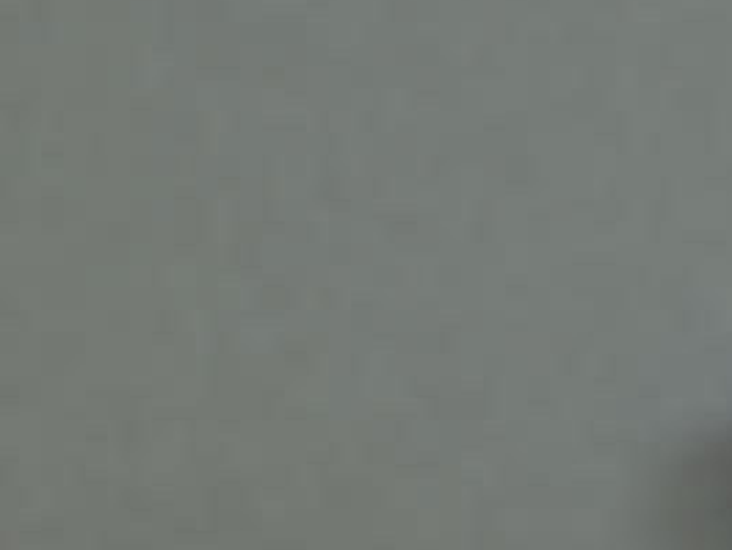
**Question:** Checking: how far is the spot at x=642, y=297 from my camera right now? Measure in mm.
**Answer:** Roughly 229 mm.

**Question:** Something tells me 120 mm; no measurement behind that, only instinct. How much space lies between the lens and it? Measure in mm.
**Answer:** Roughly 229 mm.

